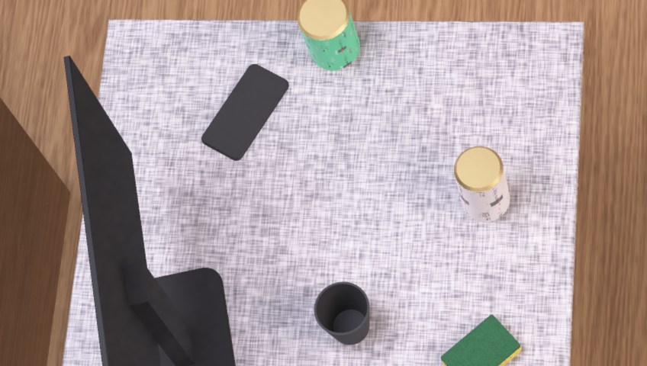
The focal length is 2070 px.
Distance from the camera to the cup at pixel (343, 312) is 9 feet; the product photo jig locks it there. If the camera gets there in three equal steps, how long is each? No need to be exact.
That comes to 3 feet.

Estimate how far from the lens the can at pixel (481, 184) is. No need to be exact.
It's 9 feet away.

